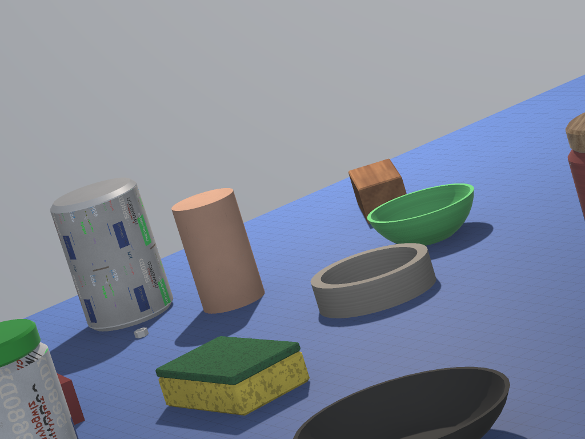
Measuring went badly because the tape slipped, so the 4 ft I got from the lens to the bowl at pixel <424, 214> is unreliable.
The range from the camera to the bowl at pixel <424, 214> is 6 ft.
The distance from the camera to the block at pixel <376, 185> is 6 ft.
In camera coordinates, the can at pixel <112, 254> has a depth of 6 ft.
